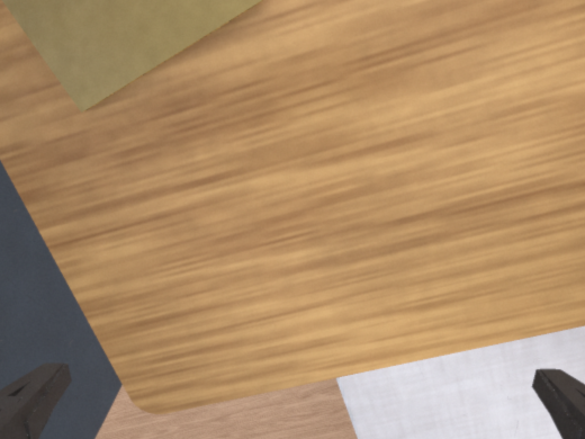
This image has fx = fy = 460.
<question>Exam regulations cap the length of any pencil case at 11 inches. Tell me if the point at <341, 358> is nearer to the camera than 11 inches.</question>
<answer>Yes</answer>
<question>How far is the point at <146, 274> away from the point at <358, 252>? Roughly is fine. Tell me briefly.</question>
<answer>I get 4 inches.</answer>
